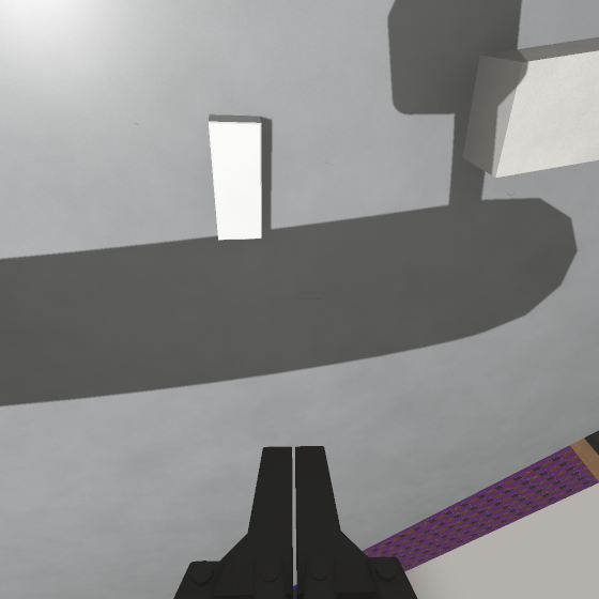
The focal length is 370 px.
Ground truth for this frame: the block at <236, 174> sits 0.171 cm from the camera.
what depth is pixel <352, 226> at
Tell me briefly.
Close to 0.215 m.
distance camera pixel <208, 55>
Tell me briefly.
Pixel <208, 55> sits about 0.153 m away.
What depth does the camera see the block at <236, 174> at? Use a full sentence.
Roughly 0.171 m. The 0.171 cm figure must have the wrong number or unit.
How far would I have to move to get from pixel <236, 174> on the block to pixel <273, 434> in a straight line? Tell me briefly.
It comes to 0.244 m.
